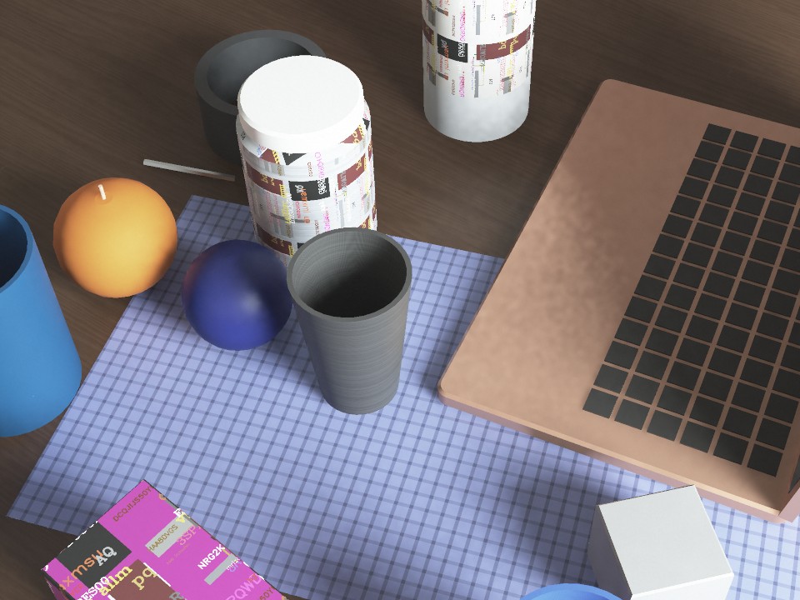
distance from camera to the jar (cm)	70.2
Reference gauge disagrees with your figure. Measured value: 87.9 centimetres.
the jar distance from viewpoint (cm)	87.9
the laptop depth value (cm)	93.2
